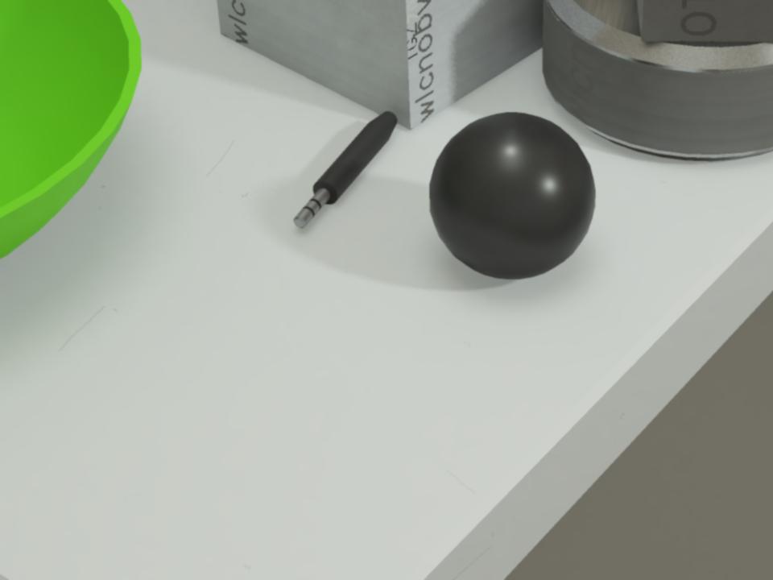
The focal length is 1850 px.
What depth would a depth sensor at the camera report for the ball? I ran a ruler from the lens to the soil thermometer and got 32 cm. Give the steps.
Real span ≈ 3.9 cm
Edge pixels: (429, 195), (595, 195)
Span in the image = 595 − 429 = 166 px
Distance = focal length × real span / span in the image = 1850 × 3.9 / 166 = 43.5 cm
